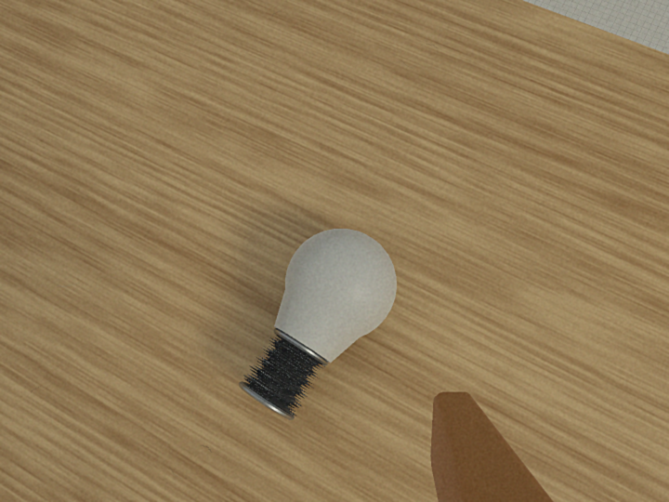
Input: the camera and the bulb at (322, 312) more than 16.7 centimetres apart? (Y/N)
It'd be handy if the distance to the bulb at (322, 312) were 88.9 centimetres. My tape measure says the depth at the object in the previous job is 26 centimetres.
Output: Y
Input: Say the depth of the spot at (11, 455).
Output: Estimated at 25.2 centimetres.
